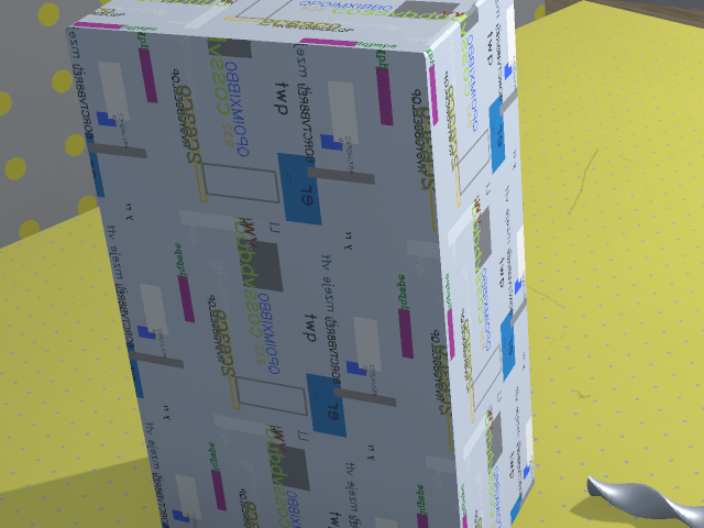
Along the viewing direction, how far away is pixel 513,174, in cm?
39.4
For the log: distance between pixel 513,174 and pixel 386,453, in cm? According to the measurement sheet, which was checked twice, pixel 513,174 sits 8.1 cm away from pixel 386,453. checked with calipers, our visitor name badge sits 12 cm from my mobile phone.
8.1
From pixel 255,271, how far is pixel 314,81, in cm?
5.8
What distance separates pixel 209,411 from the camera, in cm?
41
